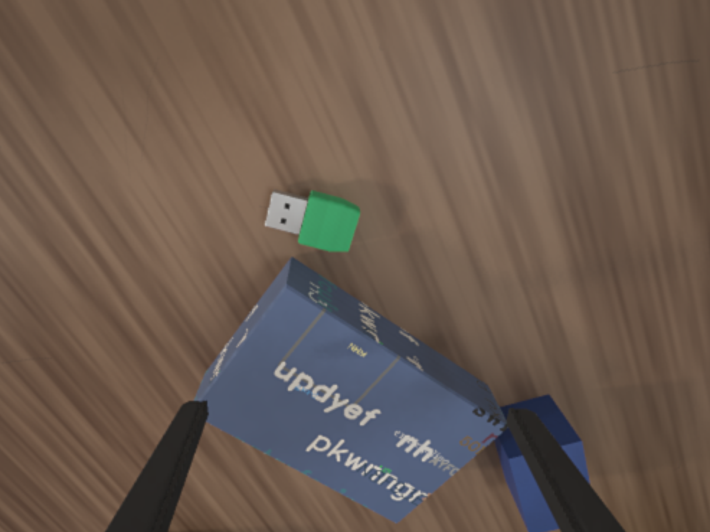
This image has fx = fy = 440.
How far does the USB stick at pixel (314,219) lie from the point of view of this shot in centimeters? The z-distance from the camera to the USB stick at pixel (314,219) is 14 cm.
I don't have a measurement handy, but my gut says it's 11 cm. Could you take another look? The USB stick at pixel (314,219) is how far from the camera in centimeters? The camera sees the USB stick at pixel (314,219) at a depth of 14 cm.
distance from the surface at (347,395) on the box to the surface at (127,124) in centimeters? As the crow flies, the surface at (347,395) on the box to the surface at (127,124) is 12 cm.
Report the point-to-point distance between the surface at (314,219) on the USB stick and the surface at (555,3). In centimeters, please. The surface at (314,219) on the USB stick and the surface at (555,3) are 9 cm apart.
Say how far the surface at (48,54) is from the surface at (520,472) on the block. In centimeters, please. Straight-line distance, the surface at (520,472) on the block to the surface at (48,54): 21 cm.
